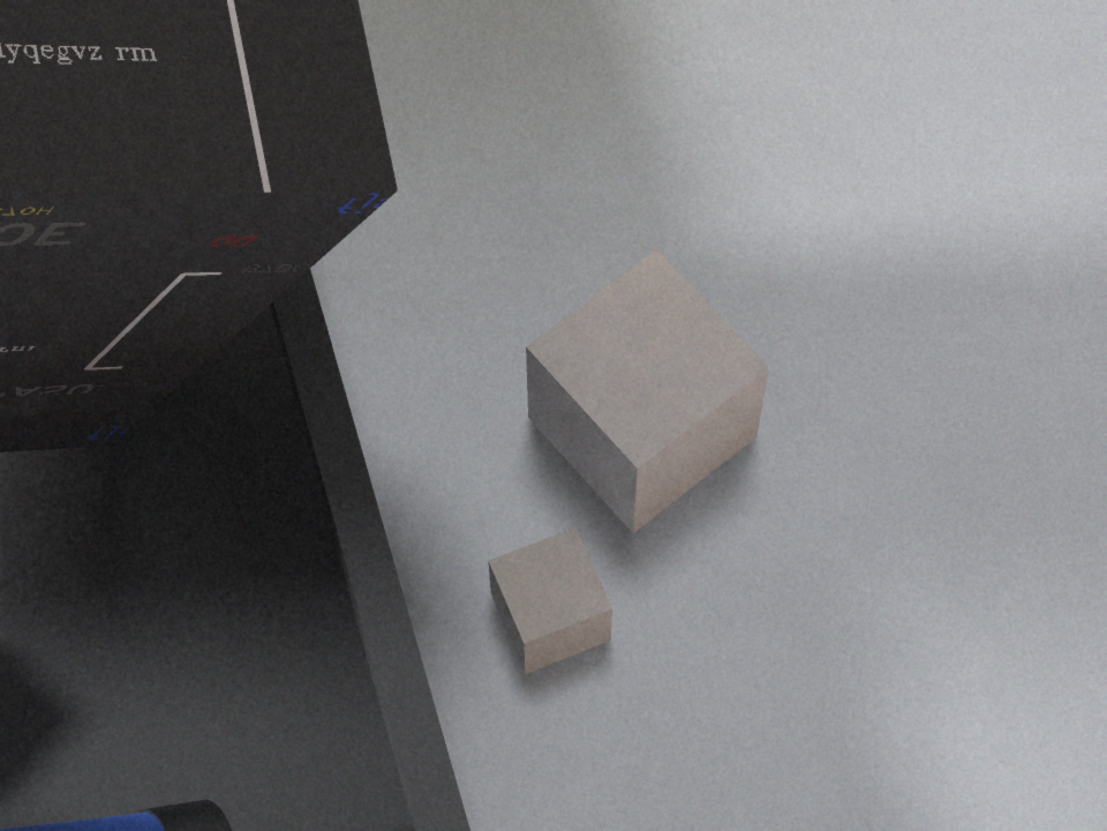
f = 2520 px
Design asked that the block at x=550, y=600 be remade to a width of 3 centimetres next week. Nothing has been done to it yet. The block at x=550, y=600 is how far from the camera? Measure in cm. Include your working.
Real size ≈ 2.9 cm
Opposite edges: (502, 619), (599, 581)
Size in pixels = sqrt((599 - 502)^2 + (619 - 581)^2) = 104 px
Distance from the camera = focal length * real size / size in pixels = 2520 * 2.9 / 104 = 70.3 cm
